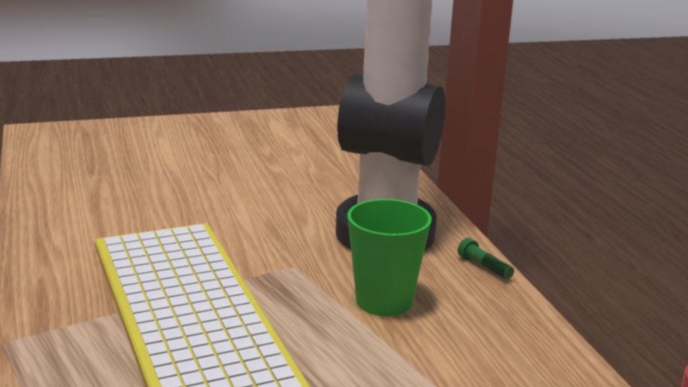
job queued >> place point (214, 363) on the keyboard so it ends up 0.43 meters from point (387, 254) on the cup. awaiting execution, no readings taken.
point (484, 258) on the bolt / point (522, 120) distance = 3.39 meters
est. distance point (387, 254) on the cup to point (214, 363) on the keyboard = 0.2 meters
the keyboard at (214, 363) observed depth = 0.82 meters
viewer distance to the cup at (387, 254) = 0.89 meters
